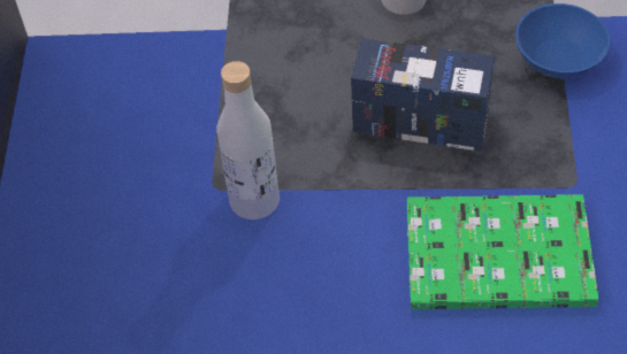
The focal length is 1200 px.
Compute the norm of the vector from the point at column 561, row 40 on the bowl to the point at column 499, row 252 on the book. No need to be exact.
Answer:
35 cm.
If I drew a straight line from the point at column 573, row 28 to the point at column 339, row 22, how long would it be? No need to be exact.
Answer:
31 cm.
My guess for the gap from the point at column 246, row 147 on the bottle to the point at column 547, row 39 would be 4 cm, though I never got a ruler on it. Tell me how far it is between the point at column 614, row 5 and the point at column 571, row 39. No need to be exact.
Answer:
102 cm.
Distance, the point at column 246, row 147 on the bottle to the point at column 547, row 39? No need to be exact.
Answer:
48 cm.
